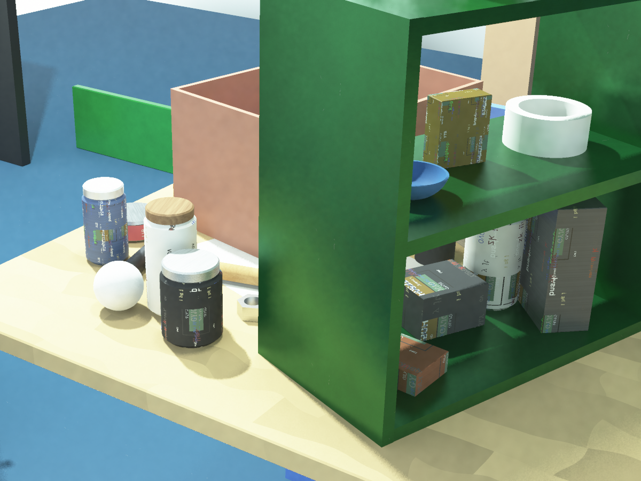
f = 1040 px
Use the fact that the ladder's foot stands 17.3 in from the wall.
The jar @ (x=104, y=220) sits 58.5 in from the camera.
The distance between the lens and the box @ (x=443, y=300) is 51.3 in.
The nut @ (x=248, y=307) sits 54.1 in from the camera.
